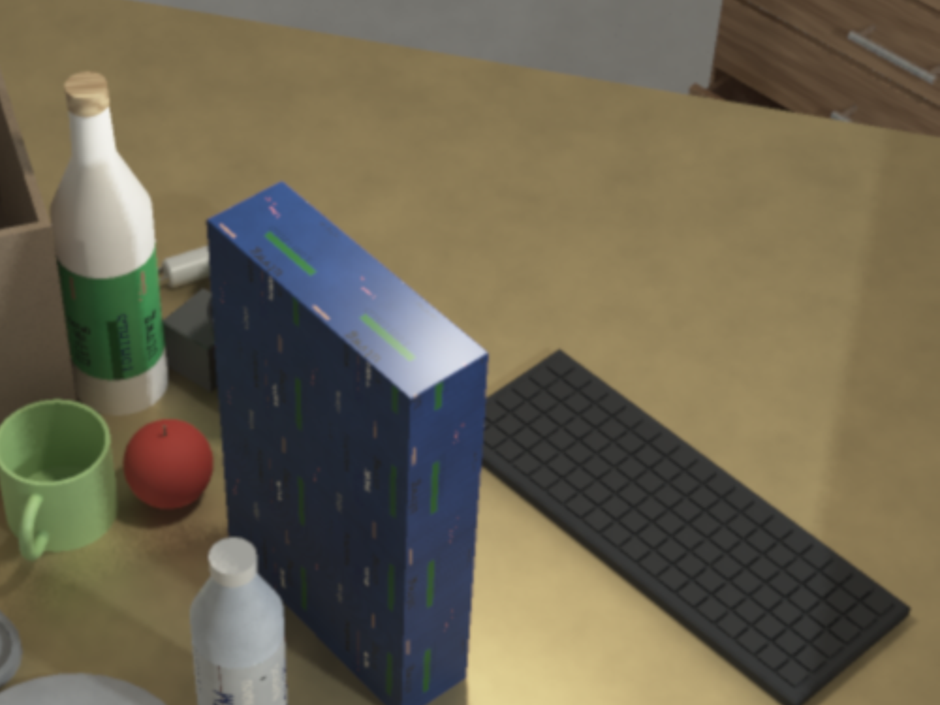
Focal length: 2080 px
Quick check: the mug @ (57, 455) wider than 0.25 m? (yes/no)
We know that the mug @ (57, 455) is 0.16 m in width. no
